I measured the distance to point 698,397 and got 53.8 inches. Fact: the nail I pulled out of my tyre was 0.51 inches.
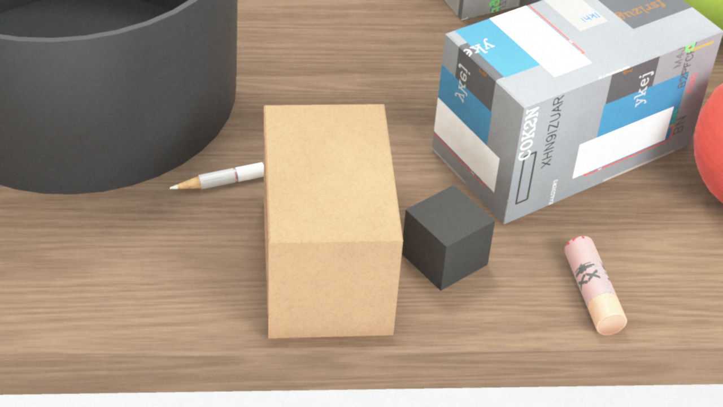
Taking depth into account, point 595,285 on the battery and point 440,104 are 4.8 inches apart.
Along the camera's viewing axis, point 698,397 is 53.8 inches out.
